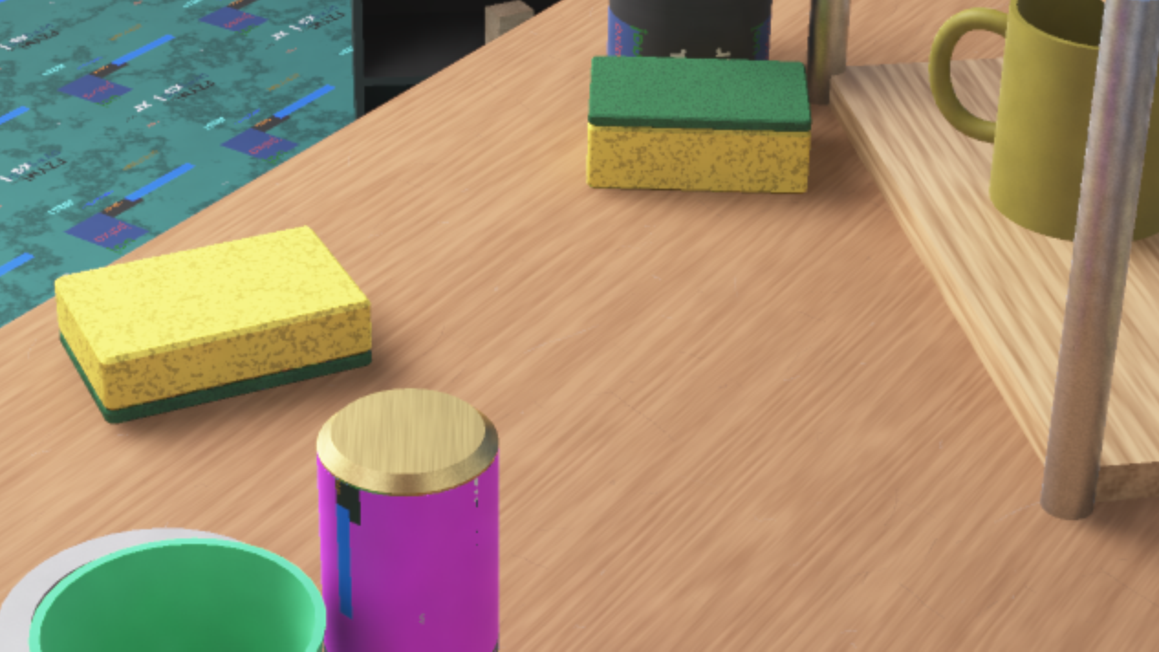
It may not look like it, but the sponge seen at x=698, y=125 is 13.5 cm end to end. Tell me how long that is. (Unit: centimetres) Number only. 13.5
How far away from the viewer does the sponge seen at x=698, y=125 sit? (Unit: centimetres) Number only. 148.7
